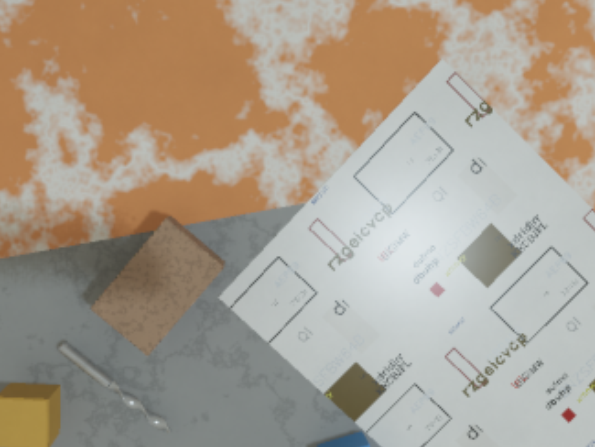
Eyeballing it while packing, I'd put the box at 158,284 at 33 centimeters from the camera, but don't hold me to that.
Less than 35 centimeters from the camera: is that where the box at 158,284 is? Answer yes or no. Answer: No
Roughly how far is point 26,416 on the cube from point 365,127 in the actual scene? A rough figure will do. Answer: 28 centimeters
